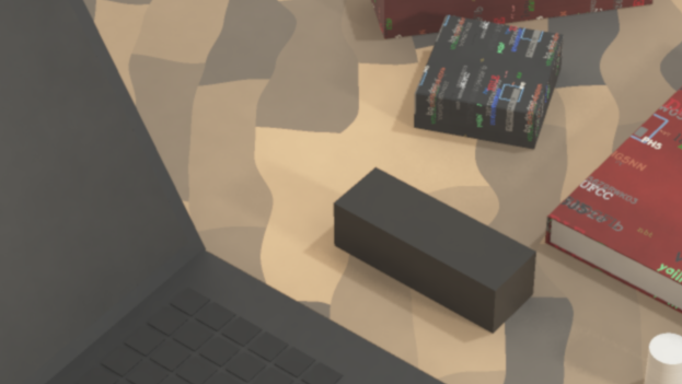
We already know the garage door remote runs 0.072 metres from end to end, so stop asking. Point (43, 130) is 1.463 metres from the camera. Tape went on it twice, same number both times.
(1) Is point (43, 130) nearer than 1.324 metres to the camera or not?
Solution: No
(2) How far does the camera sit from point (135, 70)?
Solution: Approx. 1.755 metres
